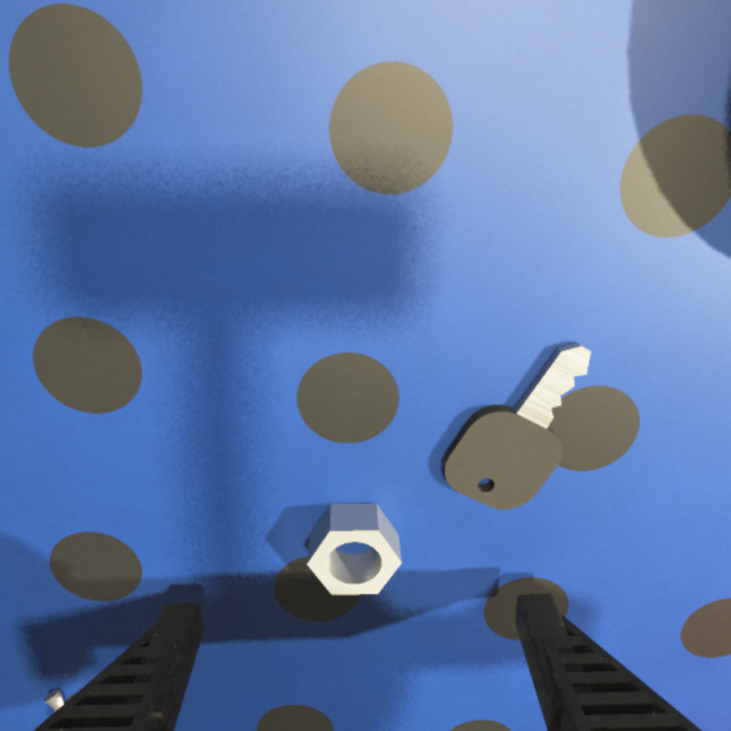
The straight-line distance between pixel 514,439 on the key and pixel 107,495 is 0.097m.
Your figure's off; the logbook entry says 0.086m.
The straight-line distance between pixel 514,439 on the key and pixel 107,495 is 0.086m.
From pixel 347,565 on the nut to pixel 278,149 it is 0.087m.
